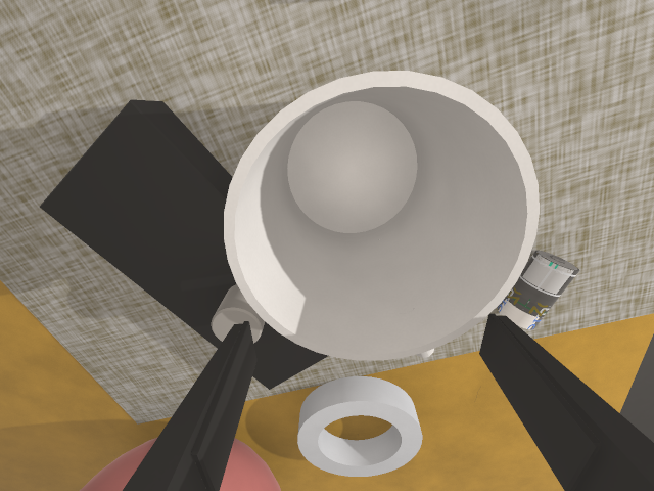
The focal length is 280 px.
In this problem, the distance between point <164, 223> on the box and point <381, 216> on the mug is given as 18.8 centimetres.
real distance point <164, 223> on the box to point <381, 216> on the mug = 18.8 centimetres
